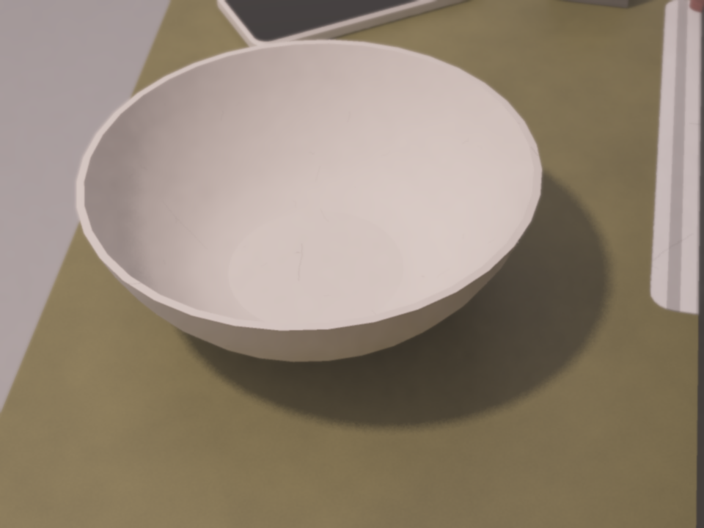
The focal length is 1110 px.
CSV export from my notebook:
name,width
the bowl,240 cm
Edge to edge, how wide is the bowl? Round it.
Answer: I think there's been a mix-up: it looks like 17 cm, not 240 cm.
